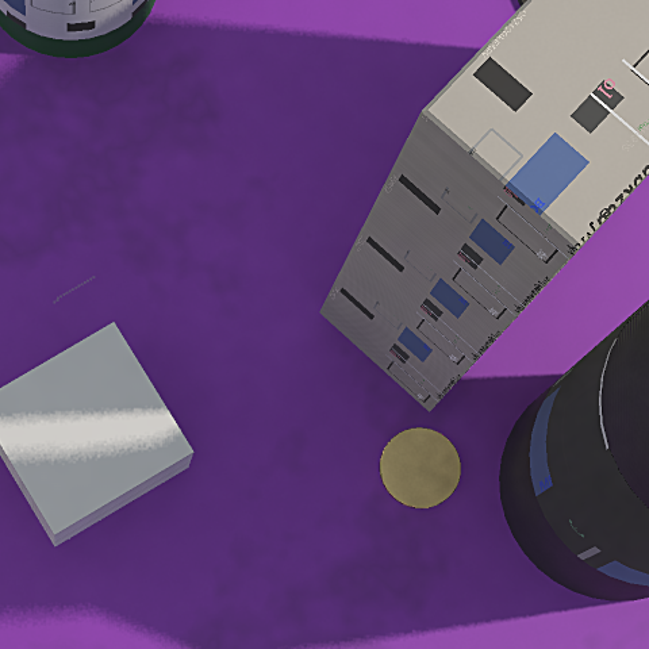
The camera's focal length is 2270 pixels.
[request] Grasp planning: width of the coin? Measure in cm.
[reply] 2.1
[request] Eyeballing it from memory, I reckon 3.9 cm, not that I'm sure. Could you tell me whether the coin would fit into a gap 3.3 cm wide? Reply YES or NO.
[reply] YES
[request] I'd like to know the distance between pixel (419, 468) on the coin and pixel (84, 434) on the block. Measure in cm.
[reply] 9
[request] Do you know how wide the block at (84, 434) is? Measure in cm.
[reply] 4.1
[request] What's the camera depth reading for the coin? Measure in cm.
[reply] 58.6
